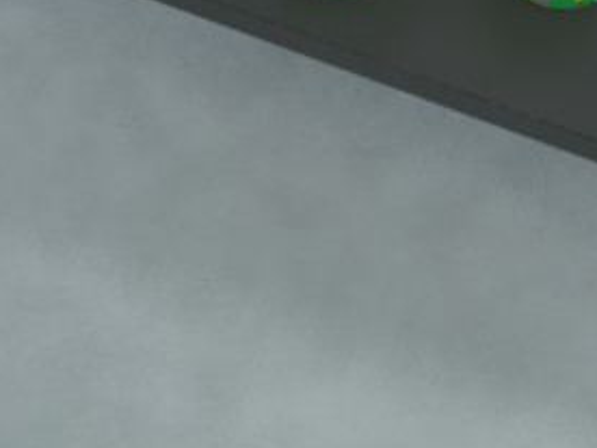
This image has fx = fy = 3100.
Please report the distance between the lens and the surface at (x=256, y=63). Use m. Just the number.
2.91
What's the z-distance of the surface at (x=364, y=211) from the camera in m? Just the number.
2.85
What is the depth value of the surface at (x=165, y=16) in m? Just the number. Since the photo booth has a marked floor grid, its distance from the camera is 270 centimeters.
2.7
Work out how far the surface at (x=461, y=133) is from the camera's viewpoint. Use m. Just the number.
2.68
